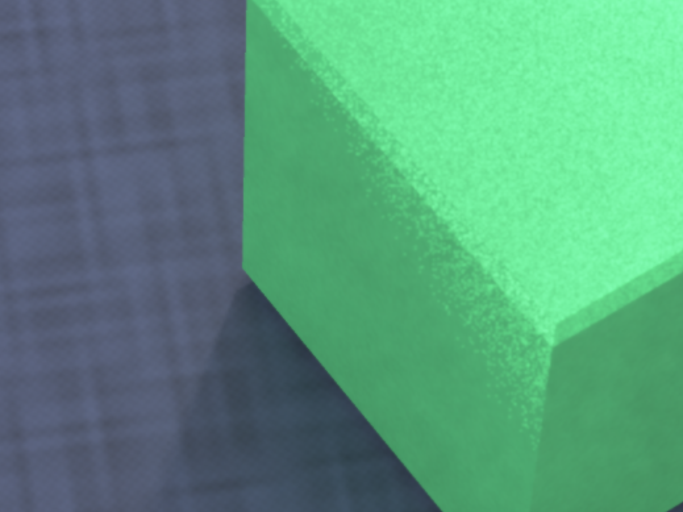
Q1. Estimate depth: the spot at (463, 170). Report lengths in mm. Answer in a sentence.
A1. That's 334 mm.

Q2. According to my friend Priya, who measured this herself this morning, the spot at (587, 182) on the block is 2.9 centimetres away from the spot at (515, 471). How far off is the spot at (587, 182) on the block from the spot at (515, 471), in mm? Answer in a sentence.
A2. The answer is 29 mm.

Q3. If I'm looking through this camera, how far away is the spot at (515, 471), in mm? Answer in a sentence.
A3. The camera is 344 mm from the spot at (515, 471).

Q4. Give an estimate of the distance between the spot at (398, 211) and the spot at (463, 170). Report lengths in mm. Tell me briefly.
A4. 9 mm

